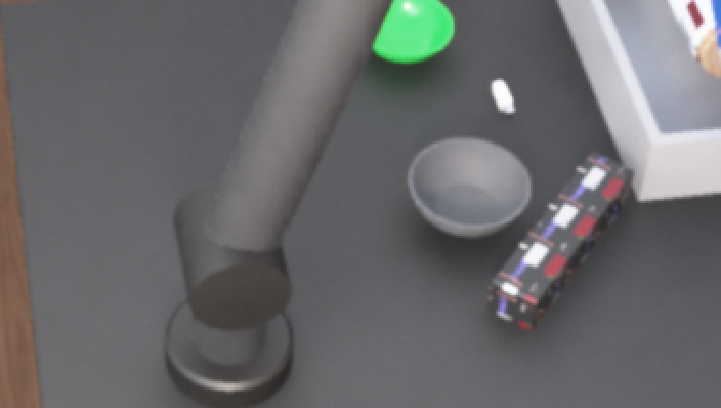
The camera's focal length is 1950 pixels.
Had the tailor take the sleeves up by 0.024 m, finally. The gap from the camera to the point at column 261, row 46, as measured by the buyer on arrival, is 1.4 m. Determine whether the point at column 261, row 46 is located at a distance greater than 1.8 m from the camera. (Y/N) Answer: N
